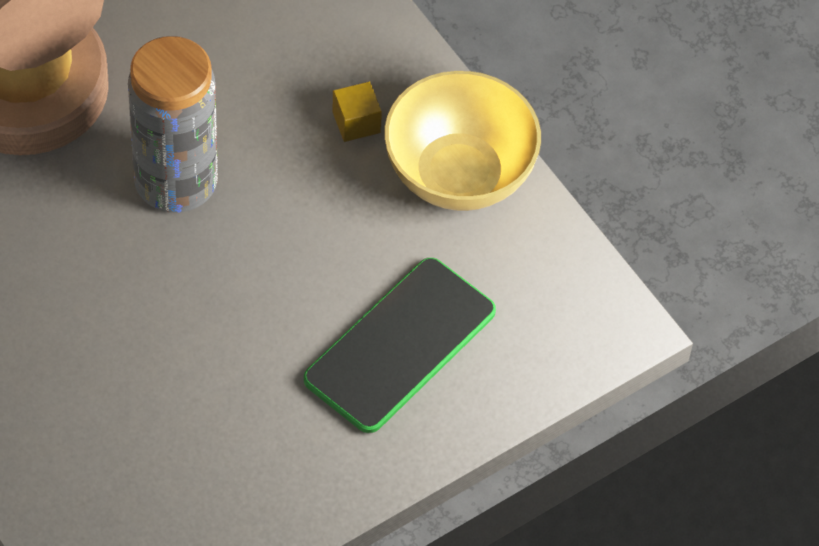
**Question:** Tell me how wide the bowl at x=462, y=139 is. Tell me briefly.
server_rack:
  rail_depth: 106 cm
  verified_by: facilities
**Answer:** I'd estimate 12 cm.

